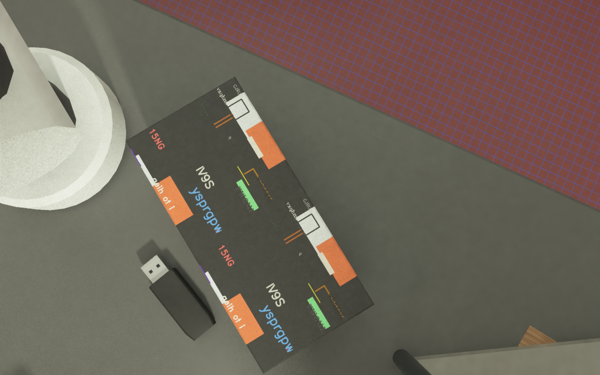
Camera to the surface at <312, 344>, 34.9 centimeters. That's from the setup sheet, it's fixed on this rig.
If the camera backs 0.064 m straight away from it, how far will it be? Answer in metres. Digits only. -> 0.413
